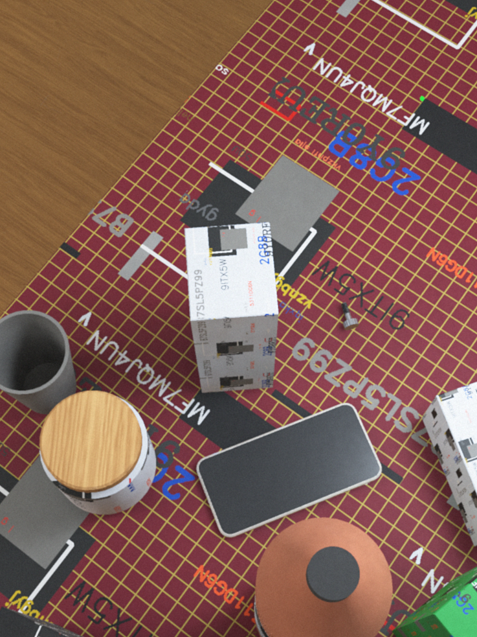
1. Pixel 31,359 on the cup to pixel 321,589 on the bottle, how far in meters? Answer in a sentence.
Pixel 31,359 on the cup and pixel 321,589 on the bottle are 0.443 meters apart.
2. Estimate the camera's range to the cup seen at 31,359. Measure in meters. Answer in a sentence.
Seen from the camera, the cup seen at 31,359 lies at a depth of 0.923 meters.
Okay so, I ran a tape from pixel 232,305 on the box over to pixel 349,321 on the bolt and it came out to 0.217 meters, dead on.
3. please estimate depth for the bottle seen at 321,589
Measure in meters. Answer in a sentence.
The distance between the lens and the bottle seen at 321,589 is 0.568 meters.
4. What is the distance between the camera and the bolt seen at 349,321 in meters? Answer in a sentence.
Measured from the camera, the bolt seen at 349,321 is 0.939 meters away.
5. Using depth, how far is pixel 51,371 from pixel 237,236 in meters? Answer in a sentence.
Measured point to point, pixel 51,371 and pixel 237,236 are 0.265 meters apart.
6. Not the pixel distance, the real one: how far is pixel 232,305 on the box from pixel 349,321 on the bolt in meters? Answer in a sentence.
Between pixel 232,305 on the box and pixel 349,321 on the bolt, the distance is 0.217 meters.
